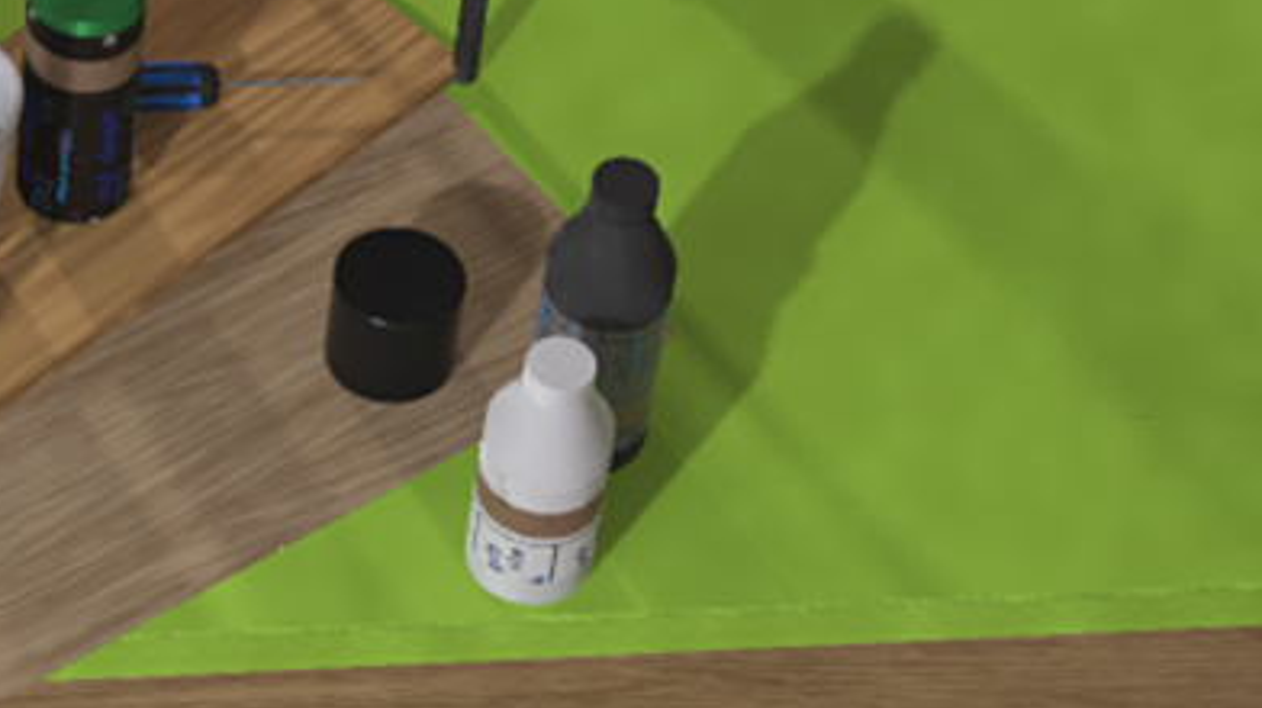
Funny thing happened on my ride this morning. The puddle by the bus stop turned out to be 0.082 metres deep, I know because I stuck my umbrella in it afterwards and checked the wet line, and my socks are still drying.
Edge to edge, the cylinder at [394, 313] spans 0.06 metres.
